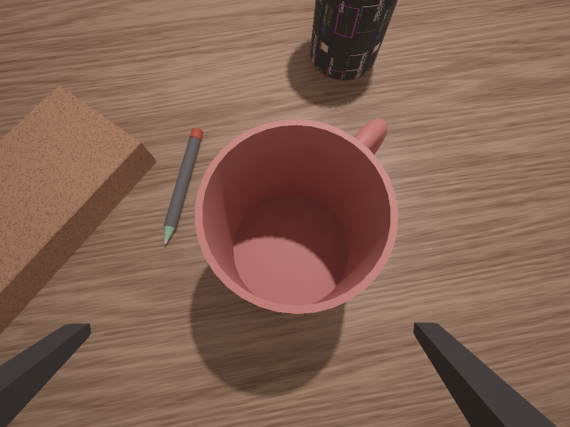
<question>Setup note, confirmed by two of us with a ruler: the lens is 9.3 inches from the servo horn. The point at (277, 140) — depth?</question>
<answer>I'd estimate 6.1 inches.</answer>
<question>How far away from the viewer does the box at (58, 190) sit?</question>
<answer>About 7.9 inches.</answer>
